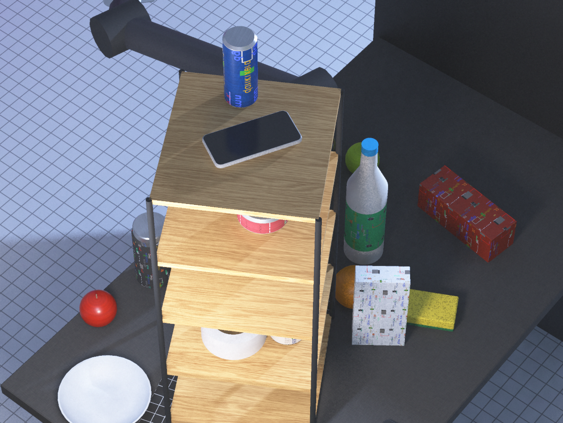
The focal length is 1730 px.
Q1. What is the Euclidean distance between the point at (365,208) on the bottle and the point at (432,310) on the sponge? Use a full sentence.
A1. A string stretched from the point at (365,208) on the bottle to the point at (432,310) on the sponge would measure 0.23 m.

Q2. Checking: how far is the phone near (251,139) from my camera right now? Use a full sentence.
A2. The scene depth at the phone near (251,139) is 2.66 m.

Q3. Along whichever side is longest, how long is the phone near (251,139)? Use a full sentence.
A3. The overall length of the phone near (251,139) works out to 0.14 m.

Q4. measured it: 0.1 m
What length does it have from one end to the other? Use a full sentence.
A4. Along its longest axis, the phone near (251,139) measures 0.1 m.

